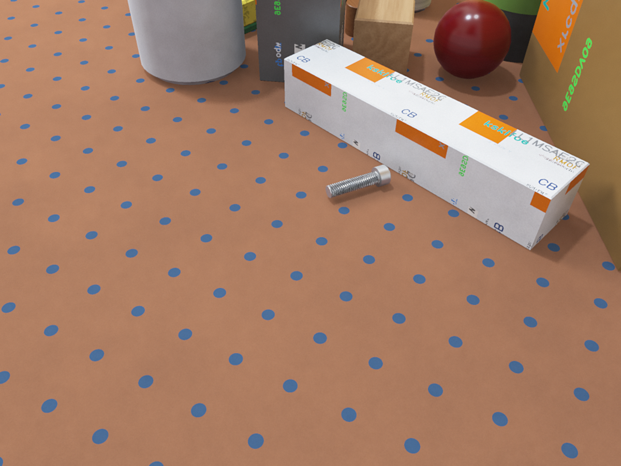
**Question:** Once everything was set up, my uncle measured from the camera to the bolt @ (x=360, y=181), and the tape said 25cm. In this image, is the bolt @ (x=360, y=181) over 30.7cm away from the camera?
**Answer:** No.

